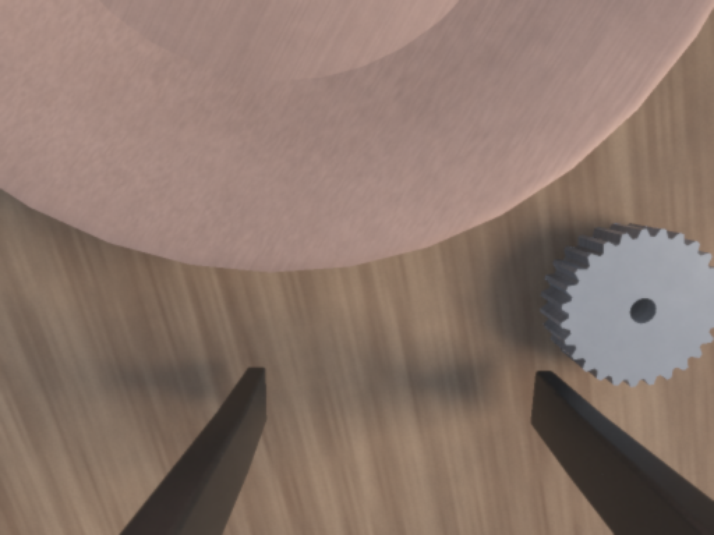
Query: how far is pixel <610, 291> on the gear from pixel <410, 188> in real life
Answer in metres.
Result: 0.068
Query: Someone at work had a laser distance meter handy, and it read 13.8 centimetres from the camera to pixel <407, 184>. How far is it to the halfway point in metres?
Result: 0.069
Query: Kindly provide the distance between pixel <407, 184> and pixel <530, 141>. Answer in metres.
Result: 0.037
